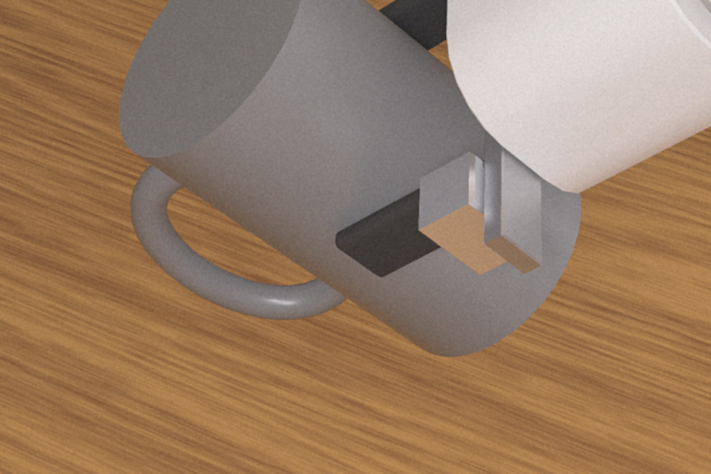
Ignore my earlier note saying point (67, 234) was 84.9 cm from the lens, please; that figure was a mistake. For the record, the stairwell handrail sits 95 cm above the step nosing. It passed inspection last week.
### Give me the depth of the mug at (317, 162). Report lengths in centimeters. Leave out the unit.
47.8

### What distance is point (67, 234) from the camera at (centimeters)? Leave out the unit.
104

